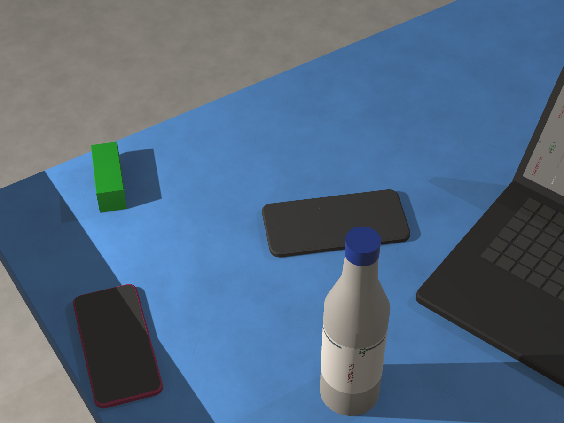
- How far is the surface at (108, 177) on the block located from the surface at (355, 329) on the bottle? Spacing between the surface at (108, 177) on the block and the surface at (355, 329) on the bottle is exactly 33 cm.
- 33 cm
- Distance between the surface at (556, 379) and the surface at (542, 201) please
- 19.5 cm
